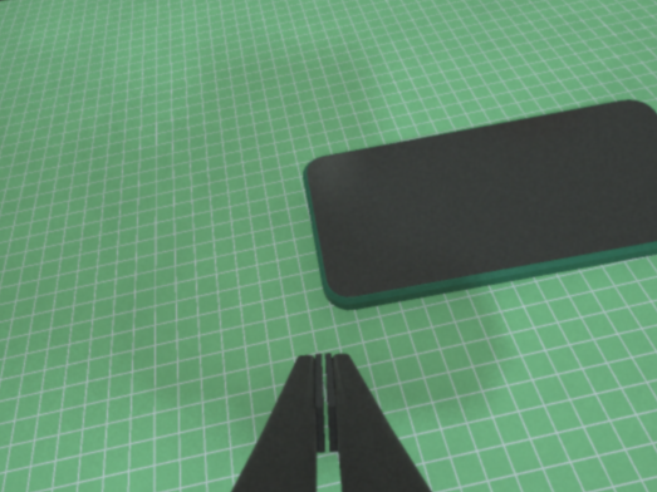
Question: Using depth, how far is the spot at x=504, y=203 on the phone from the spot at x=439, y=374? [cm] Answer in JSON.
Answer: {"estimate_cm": 7.2}

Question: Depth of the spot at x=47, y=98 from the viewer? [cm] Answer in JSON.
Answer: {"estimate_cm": 27.3}

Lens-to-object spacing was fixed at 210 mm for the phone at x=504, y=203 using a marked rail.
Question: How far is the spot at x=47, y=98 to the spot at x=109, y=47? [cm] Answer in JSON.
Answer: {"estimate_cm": 5.6}

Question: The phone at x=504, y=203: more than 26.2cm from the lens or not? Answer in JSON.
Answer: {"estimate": false}

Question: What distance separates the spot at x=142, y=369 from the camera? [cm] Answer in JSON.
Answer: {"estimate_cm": 19.3}

